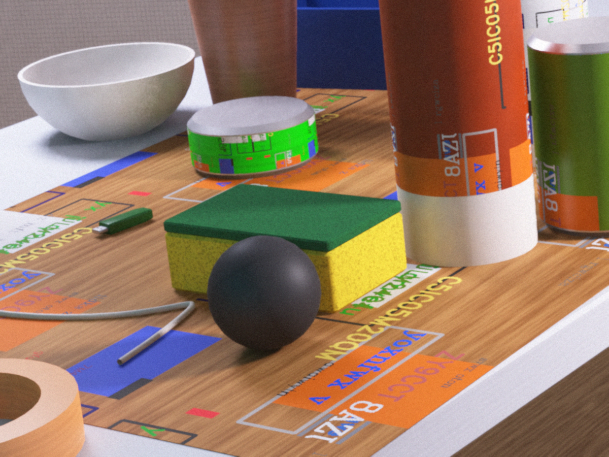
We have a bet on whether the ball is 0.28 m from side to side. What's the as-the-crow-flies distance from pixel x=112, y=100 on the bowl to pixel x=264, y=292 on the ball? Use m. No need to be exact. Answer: 0.44 m
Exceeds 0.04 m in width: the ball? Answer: yes
